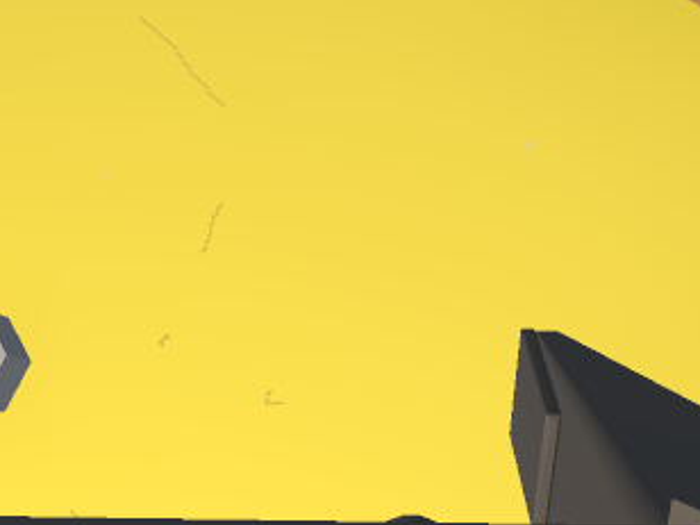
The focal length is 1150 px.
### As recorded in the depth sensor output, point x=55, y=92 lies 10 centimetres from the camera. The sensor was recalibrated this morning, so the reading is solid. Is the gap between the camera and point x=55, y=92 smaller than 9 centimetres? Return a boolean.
False

